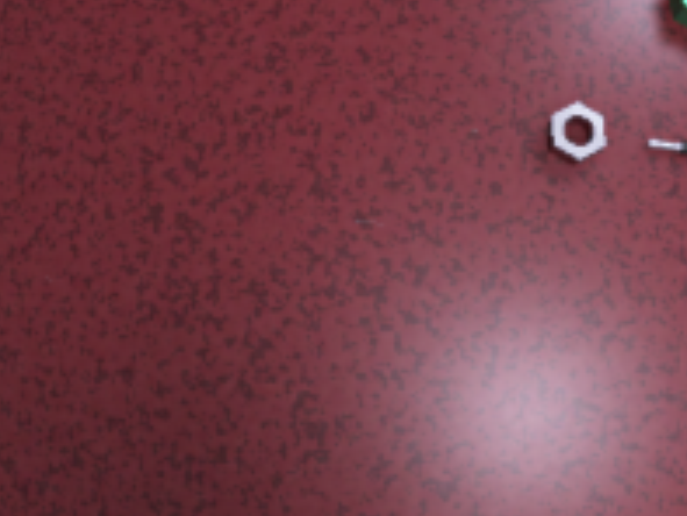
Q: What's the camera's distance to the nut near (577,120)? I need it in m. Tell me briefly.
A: About 0.35 metres from the camera.
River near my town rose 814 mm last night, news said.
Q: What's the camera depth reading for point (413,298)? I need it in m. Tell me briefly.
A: Roughly 0.348 metres.
